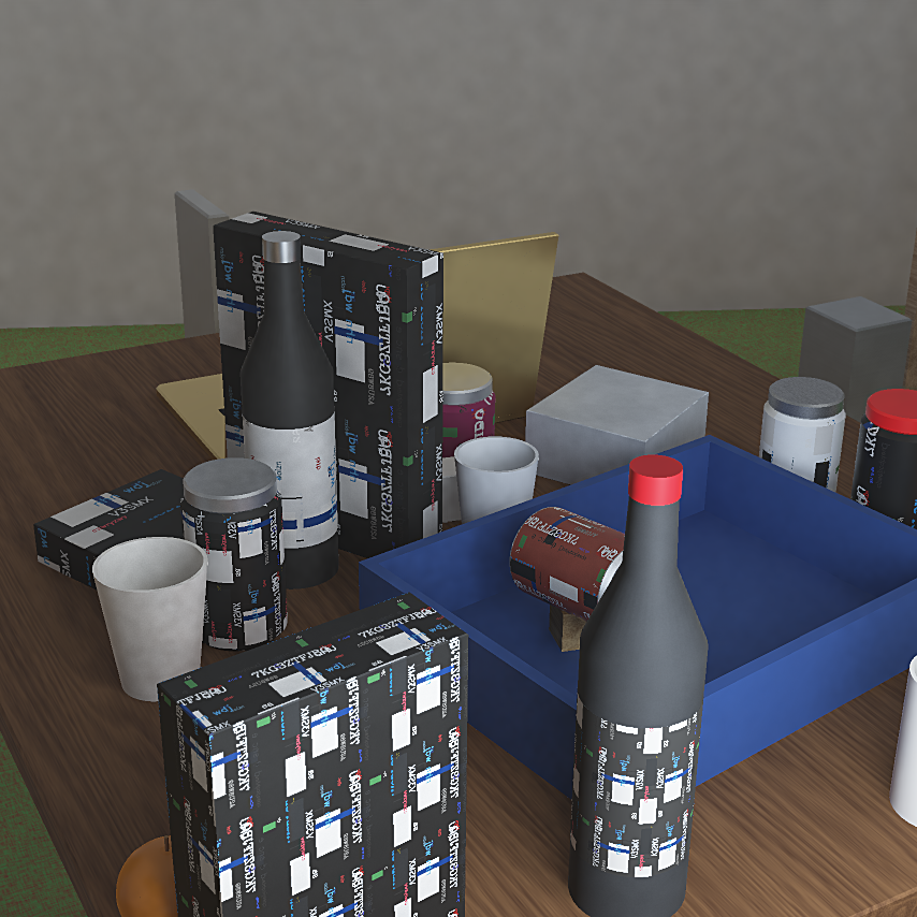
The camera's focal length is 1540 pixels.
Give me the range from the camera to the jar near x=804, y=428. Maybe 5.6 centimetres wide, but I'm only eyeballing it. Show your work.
Actual size ≈ 7.3 cm
Edge pixels: (762, 426), (842, 437)
Apparent size = sqrt((842 - 762)^2 + (437 - 426)^2) = 81 px
Distance from the camera = focal length * actual size / apparent size = 1540 * 7.3 / 81 = 138.8 cm
